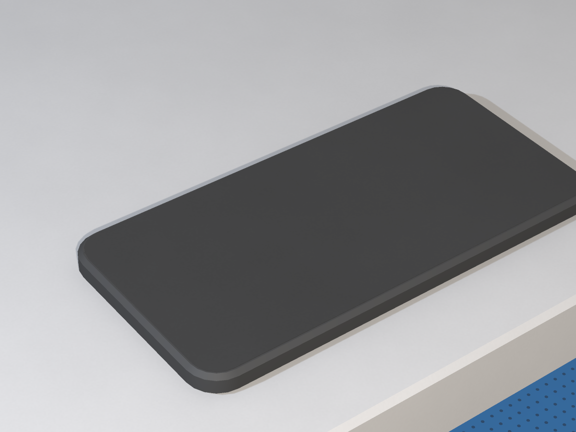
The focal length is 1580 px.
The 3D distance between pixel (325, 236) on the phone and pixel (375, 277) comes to 2.4 cm.
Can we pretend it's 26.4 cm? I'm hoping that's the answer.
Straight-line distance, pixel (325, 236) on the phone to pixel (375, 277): 2.4 cm.
